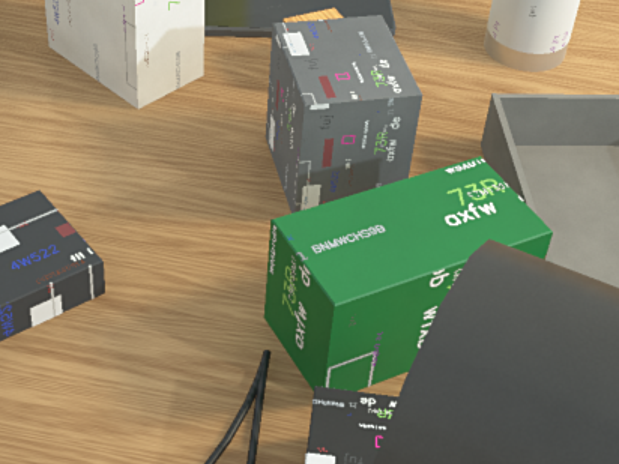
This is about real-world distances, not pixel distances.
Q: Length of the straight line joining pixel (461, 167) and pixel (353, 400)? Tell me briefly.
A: About 15 cm.
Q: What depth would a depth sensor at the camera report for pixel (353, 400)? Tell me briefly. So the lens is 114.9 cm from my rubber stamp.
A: Depth: 55.2 cm.
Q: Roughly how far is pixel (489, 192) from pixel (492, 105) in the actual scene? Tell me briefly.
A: approx 13.5 cm
